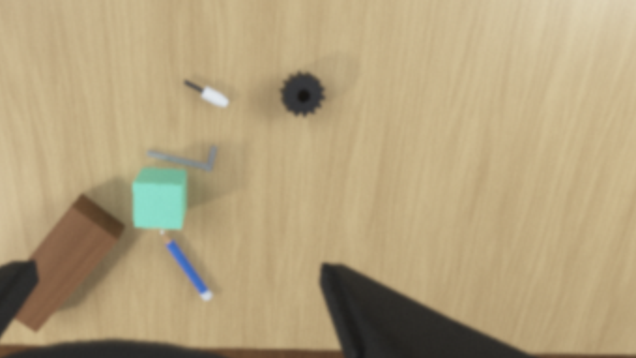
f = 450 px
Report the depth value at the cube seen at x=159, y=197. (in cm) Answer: Approx. 35 cm
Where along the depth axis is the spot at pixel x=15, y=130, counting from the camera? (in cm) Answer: Approx. 34.6 cm
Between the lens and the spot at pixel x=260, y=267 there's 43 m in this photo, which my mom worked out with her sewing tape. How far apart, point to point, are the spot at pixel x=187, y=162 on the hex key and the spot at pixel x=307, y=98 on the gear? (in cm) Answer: Approx. 11.4 cm
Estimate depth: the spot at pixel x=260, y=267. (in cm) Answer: That 43 m doesn't fit this picture. I'd estimate 43.3 cm.
